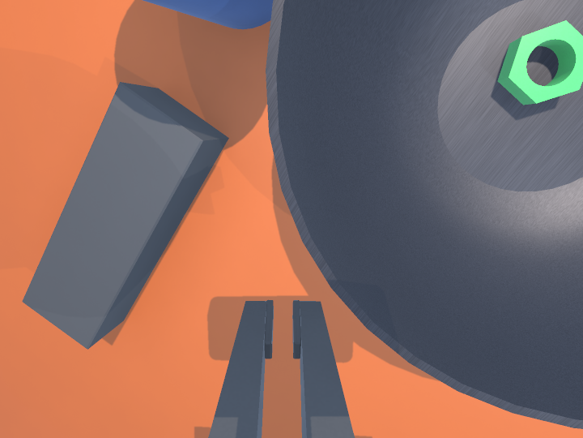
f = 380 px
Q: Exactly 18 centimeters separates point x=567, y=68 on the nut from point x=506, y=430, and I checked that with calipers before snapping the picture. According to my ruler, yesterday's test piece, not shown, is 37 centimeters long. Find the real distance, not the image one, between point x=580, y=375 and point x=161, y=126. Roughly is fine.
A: I get 18 centimeters.
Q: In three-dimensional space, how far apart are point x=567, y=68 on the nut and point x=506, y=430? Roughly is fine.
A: It comes to 18 centimeters.
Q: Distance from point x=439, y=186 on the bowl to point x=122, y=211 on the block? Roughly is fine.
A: It comes to 15 centimeters.
